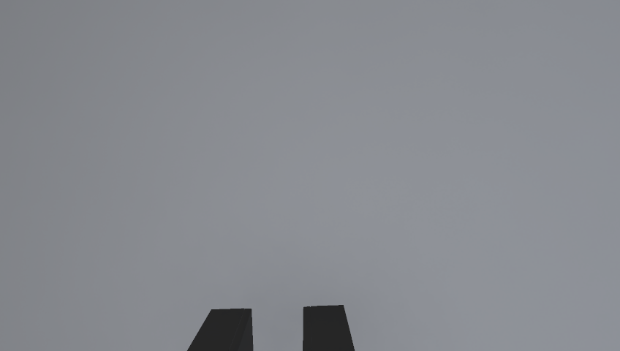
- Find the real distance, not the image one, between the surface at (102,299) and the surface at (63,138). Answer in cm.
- 6.5 cm
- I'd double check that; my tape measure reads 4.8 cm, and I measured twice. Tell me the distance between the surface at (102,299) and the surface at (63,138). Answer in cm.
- 4.8 cm
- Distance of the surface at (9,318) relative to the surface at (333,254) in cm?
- 9.1 cm
